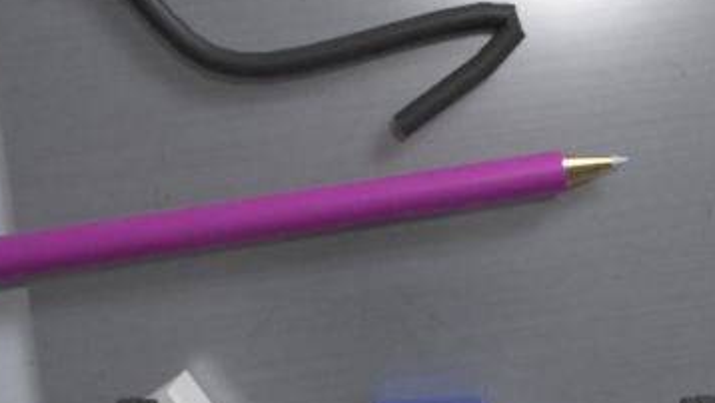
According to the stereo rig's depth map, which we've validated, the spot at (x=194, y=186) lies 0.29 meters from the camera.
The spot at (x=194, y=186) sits 0.29 meters from the camera.
